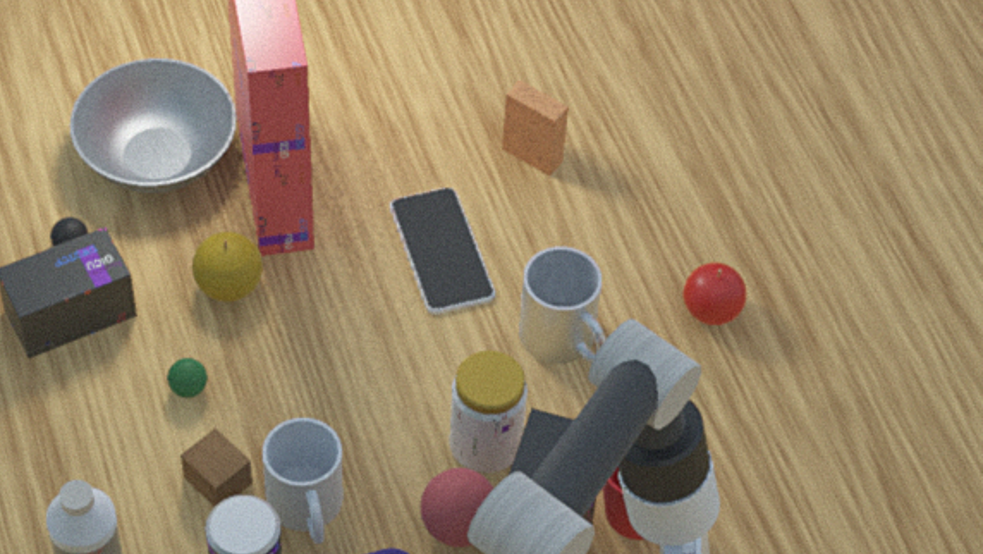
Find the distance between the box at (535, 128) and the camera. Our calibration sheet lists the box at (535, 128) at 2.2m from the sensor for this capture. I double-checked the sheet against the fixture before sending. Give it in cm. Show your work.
Distance ≈ 220.0 cm (given)
There's nothing to calculate: the depth is 220.0 cm.
